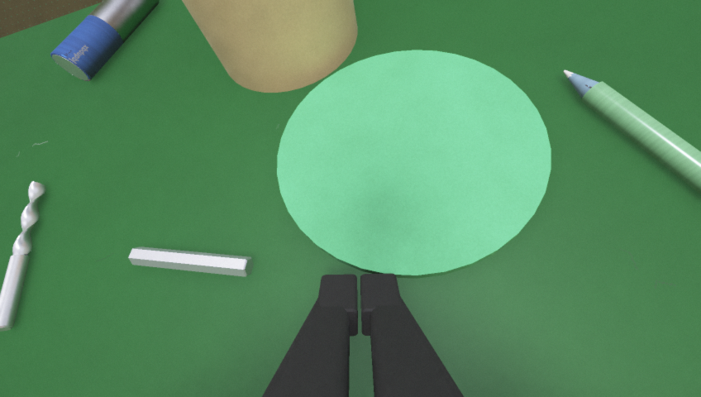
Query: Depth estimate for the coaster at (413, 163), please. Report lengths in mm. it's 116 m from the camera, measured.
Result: I think there's been a mix-up: it looks like 116 millimetres, not 116 m.
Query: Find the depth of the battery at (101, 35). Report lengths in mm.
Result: Maybe 171 millimetres.
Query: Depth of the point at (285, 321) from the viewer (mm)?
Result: The point at (285, 321) sits about 103 millimetres away.
